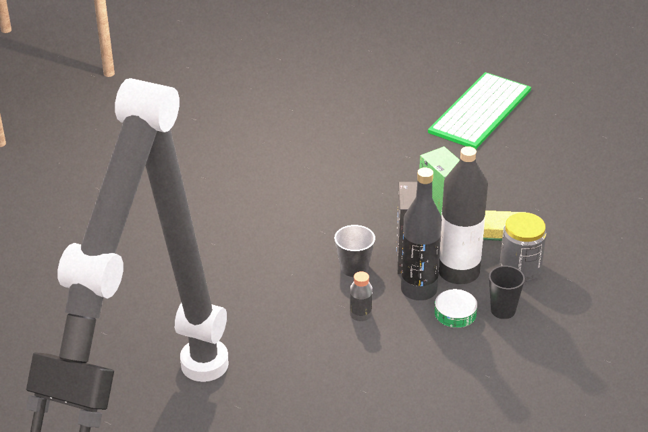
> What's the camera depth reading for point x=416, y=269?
8.6 feet
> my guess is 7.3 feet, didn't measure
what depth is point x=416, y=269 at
8.6 feet
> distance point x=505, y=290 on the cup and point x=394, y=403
1.1 feet
